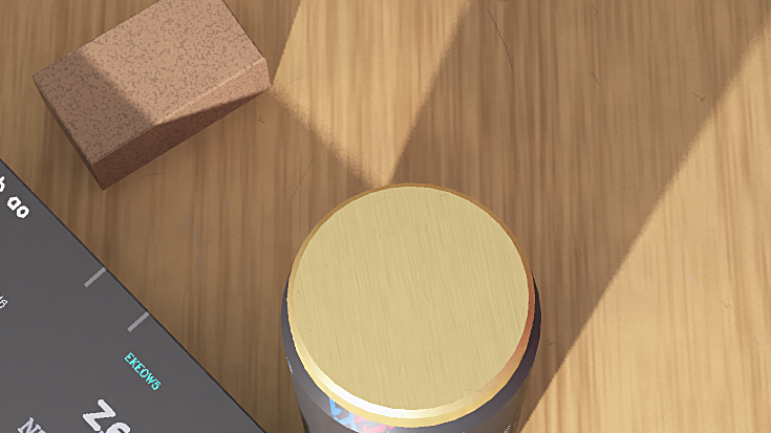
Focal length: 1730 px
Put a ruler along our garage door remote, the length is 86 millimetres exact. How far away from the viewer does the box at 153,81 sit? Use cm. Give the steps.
True size ≈ 7.8 cm
Opposite edges: (65, 134), (242, 26)
Size in the image = √((242 − 65)² + (134 − 26)²) = 207 px
Depth = focal length × true size / size in the image = 1730 × 7.8 / 207 = 65.2 cm
